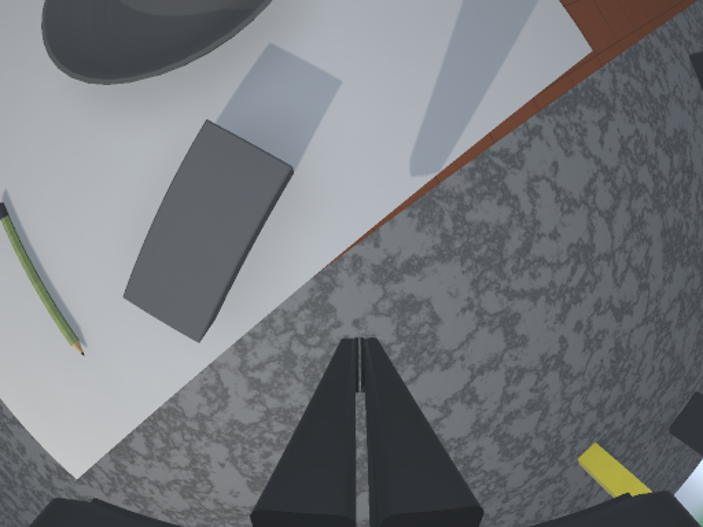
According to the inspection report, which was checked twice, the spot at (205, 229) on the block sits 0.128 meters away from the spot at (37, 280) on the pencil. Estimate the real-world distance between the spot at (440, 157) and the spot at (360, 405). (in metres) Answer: 0.705
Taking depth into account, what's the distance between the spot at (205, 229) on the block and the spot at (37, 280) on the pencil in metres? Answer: 0.128
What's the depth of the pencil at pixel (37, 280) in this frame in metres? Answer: 0.138
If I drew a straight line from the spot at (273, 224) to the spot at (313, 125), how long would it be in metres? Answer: 0.051
